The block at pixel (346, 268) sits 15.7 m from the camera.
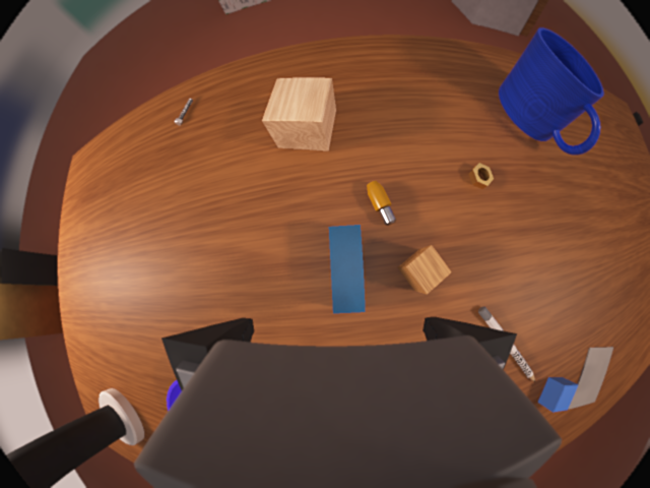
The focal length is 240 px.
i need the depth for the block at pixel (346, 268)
That 15.7 m doesn't fit this picture. I'd estimate 15.7 cm.

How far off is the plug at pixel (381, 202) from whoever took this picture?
17.5 cm

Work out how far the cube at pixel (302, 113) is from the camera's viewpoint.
15.5 cm

